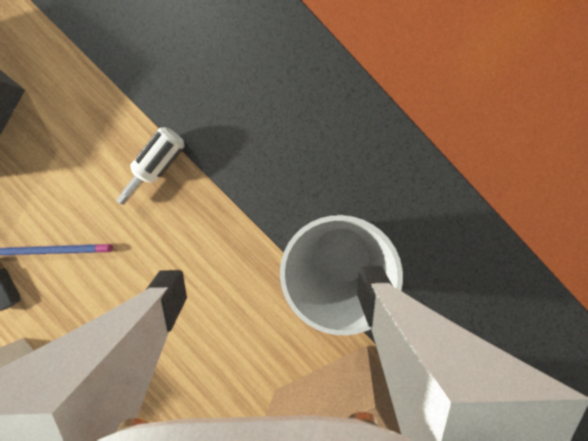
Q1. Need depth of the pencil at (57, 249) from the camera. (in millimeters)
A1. 306 millimetres

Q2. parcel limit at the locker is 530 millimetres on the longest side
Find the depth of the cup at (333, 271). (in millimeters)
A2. 265 millimetres

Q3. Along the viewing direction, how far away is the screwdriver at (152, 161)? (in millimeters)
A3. 265 millimetres

